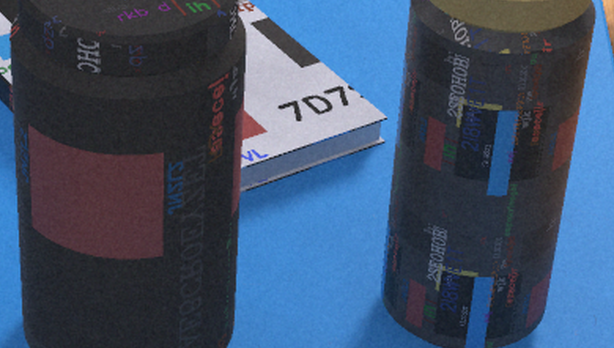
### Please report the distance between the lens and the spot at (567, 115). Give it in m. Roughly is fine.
0.62 m

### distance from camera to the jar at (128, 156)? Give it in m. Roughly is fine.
0.58 m

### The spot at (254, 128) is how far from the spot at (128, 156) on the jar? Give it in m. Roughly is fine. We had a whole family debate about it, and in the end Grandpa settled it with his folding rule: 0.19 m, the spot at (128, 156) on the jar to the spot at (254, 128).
0.19 m

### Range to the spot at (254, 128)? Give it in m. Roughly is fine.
0.78 m

